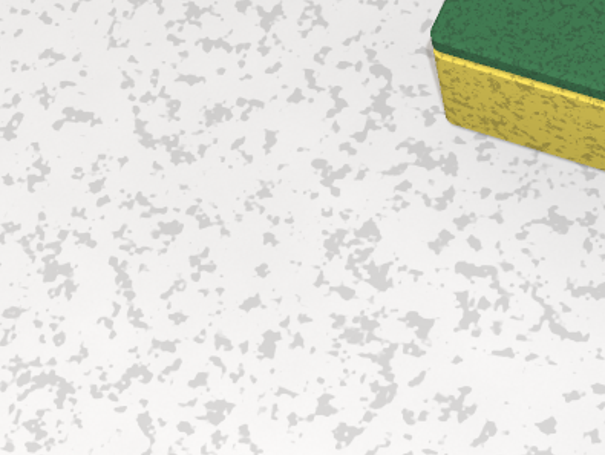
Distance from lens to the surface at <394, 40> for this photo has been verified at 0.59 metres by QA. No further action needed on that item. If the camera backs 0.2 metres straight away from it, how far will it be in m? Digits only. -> 0.79
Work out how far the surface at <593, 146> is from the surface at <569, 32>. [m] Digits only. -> 0.035
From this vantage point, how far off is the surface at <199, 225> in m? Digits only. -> 0.572
